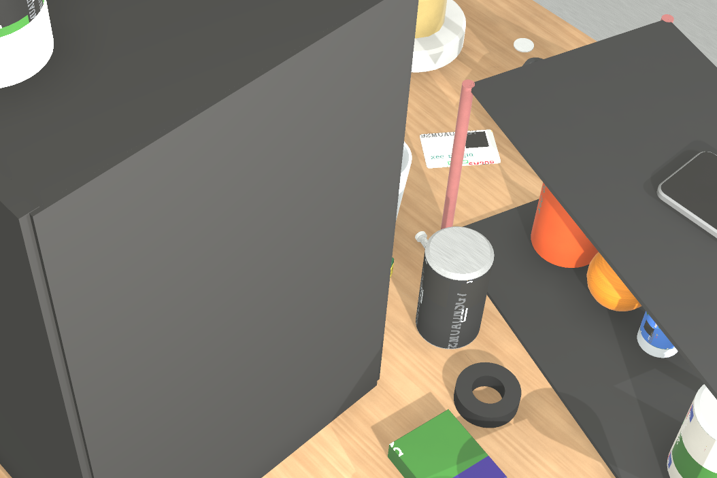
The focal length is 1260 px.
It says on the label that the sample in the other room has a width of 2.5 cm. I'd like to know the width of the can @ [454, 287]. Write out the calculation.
Distance ≈ 121.2 cm
Endpoints: (420, 283), (486, 292)
Apparent size = √((486 - 420)² + (292 - 283)²) = 67 px
Actual size = distance × apparent size / focal length = 121.2 × 67 / 1260 = 6.4 cm
